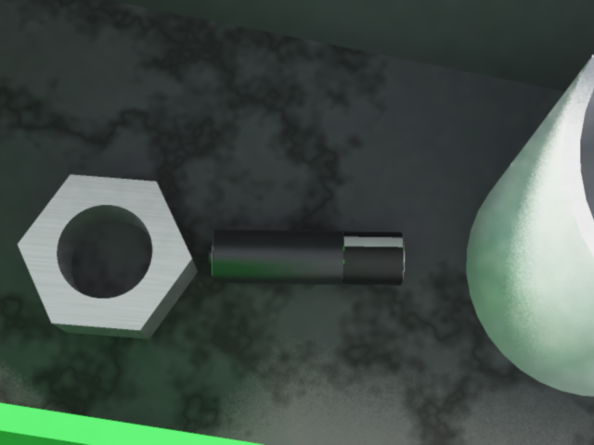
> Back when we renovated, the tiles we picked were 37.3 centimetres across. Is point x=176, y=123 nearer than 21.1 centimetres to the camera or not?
no
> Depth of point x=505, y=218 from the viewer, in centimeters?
25.5 centimetres
